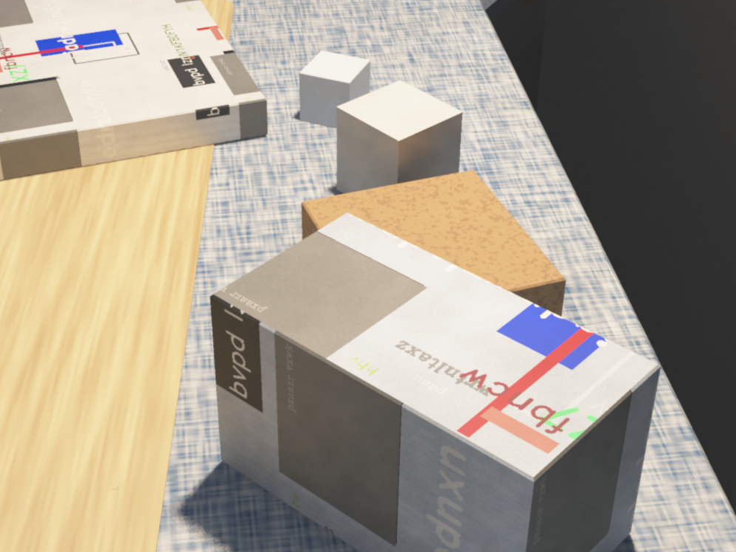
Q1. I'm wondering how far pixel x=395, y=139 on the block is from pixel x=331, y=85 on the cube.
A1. ~94 millimetres

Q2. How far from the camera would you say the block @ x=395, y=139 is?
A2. ~576 millimetres

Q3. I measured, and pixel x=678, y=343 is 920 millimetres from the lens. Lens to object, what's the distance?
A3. 920 millimetres

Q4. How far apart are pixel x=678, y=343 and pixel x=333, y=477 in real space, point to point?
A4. ~540 millimetres

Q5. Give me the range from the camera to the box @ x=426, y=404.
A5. ~388 millimetres

